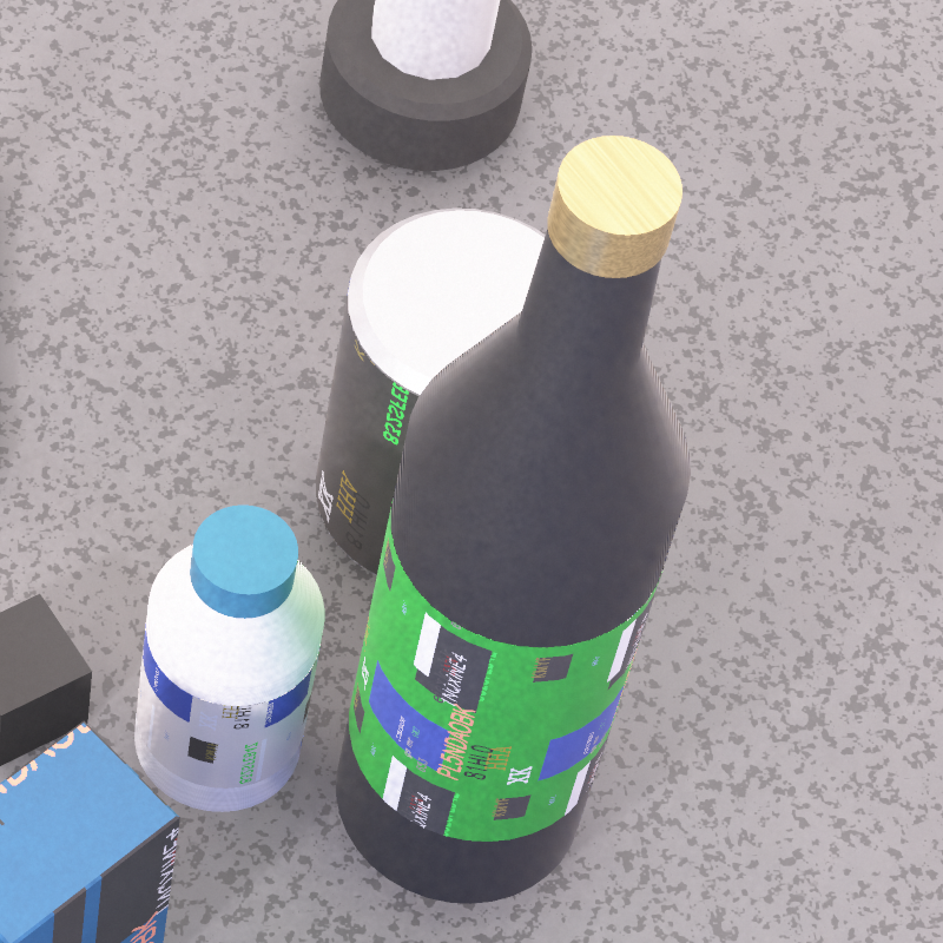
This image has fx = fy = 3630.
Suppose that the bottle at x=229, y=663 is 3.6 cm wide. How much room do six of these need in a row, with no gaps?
21.6 cm
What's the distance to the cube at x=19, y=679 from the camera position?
77.7 cm
